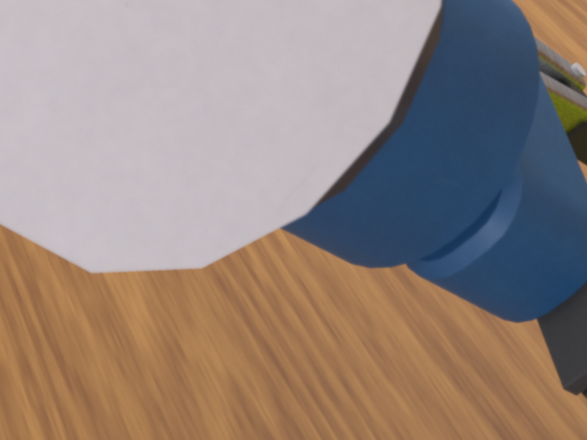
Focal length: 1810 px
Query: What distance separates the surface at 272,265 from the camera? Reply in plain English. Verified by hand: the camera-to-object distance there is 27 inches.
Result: That's given as 27 inches.
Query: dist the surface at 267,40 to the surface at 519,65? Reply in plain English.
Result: I get 3.4 inches.
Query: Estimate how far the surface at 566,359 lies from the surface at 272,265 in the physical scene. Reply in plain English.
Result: Straight line: 11.6 inches.
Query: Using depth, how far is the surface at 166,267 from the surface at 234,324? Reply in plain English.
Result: Straight line: 13.6 inches.
